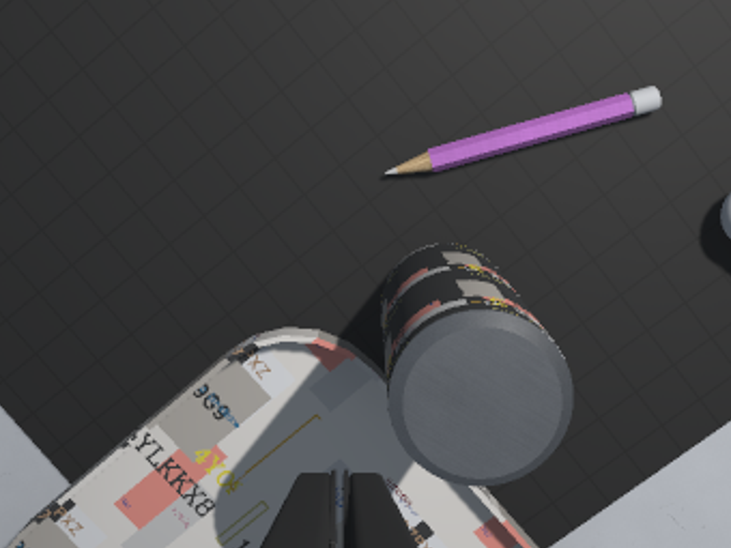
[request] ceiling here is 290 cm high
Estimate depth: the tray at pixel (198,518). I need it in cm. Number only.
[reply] 42
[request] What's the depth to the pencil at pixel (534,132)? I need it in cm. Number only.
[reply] 38.4
